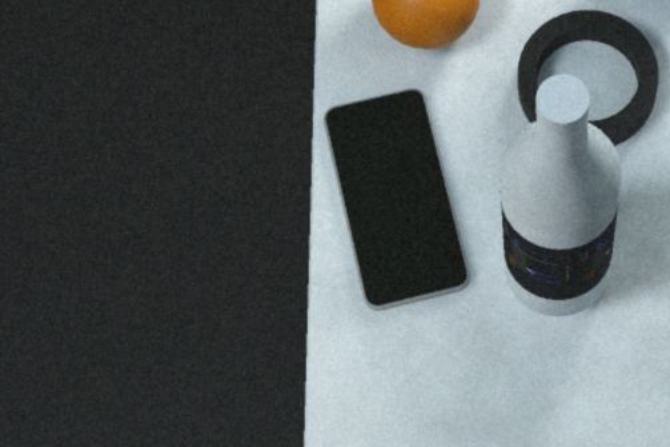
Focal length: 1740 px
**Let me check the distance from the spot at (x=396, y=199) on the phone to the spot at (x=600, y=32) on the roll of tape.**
0.2 m

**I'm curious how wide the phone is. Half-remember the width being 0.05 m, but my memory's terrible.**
0.08 m

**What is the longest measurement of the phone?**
0.16 m

